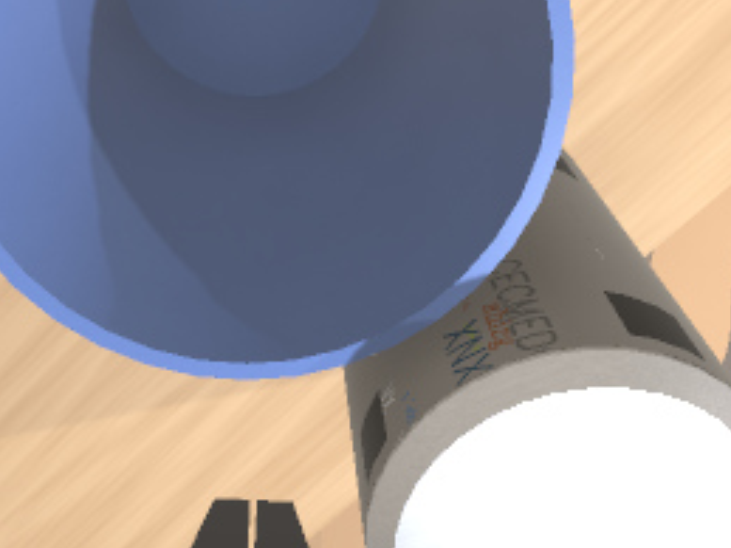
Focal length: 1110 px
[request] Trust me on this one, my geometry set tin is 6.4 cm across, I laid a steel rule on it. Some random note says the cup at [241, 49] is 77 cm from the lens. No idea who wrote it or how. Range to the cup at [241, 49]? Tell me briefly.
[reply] About 25.3 cm.
